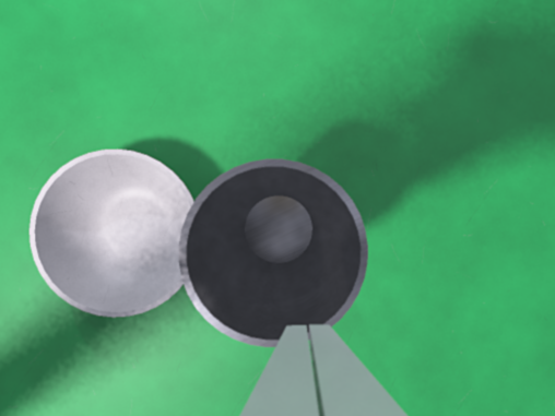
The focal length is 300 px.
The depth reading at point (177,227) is 21.3 centimeters.
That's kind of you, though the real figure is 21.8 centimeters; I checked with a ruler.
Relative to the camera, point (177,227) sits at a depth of 21.8 centimeters.
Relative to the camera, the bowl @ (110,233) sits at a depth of 22.1 centimeters.
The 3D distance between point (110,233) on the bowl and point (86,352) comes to 9.1 centimeters.
